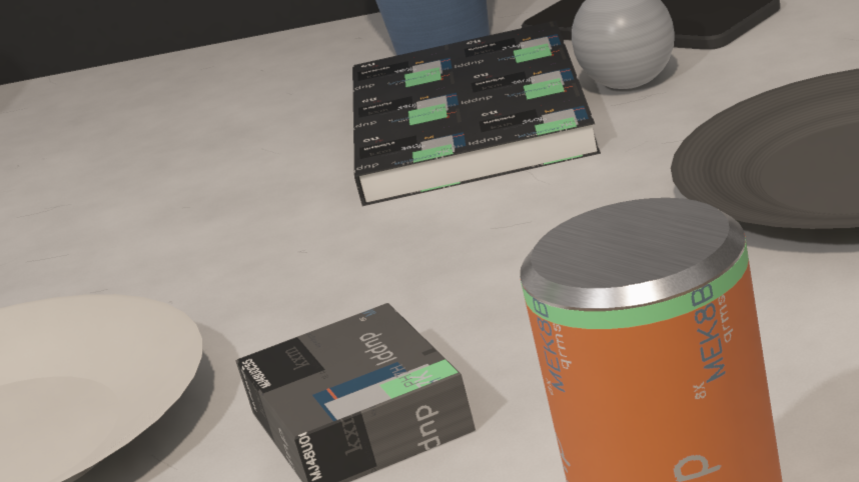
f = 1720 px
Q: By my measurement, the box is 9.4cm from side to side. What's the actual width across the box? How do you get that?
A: Physical span = 9.4 cm (from the question)
No estimate is needed, so the answer is 9.4 cm.
